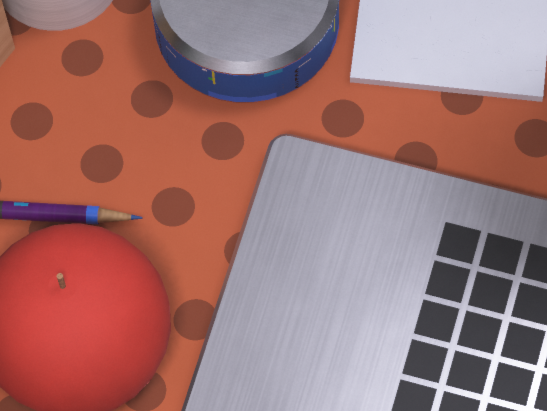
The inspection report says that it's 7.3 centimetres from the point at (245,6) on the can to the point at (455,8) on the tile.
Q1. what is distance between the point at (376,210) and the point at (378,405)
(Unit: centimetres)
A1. About 6.5 centimetres.

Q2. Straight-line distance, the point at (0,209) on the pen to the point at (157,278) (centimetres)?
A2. About 7.2 centimetres.

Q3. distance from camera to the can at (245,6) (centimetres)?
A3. About 67 centimetres.

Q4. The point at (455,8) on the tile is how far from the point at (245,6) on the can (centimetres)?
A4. 7.3 centimetres.

